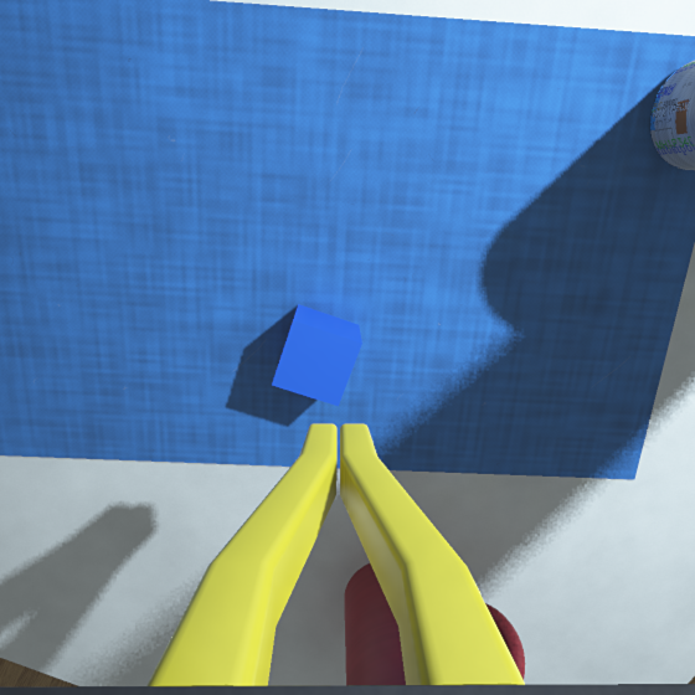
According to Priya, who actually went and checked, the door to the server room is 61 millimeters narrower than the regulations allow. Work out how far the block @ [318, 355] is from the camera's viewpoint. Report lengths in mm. 264 millimeters
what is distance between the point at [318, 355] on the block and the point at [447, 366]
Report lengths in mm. 86 millimeters
